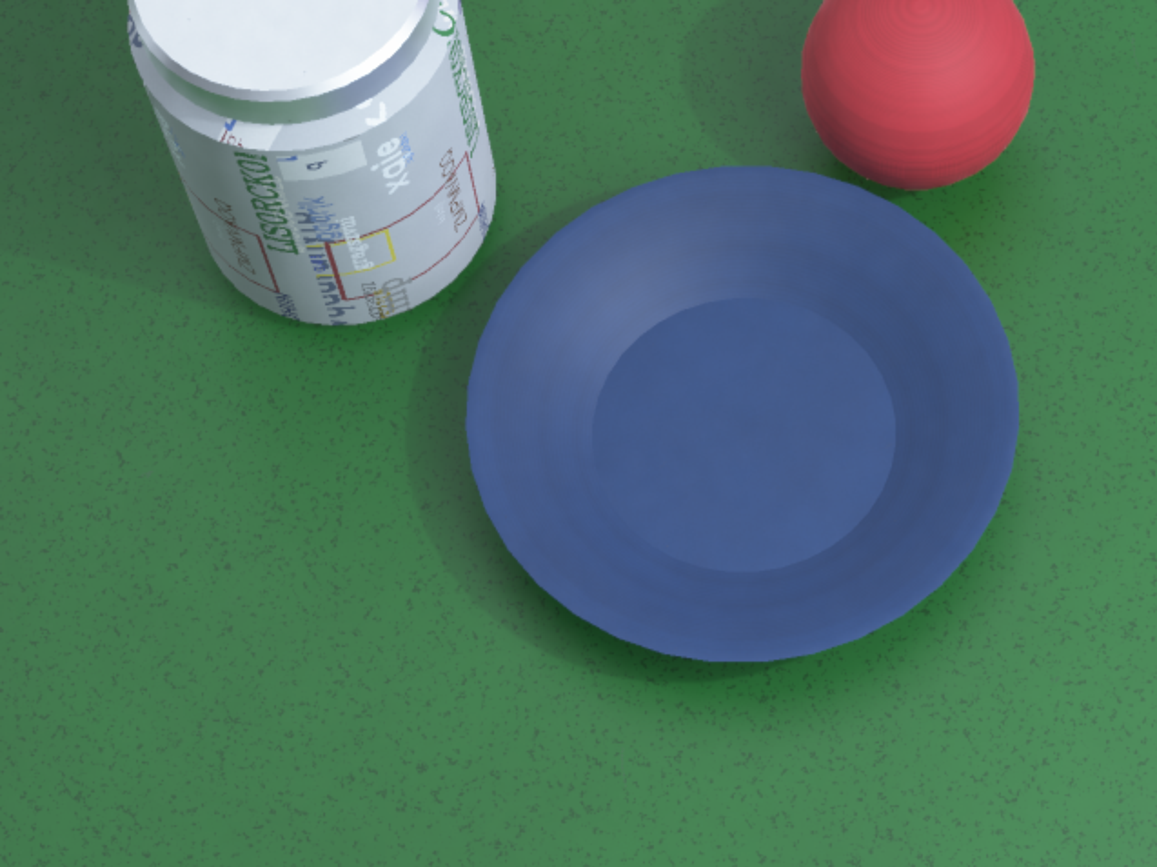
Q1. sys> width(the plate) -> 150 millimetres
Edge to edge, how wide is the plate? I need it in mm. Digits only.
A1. 150

